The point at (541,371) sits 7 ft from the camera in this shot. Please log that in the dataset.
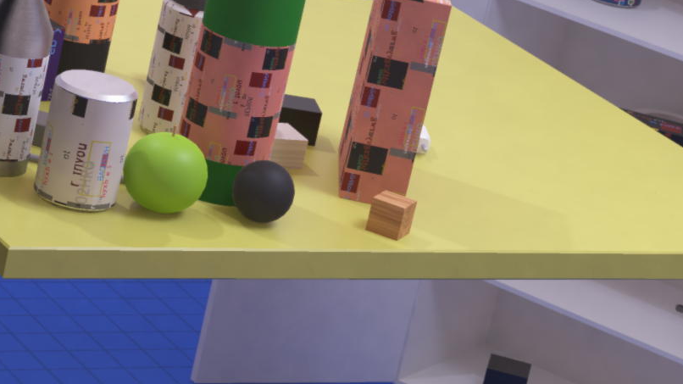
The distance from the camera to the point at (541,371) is 7 ft.
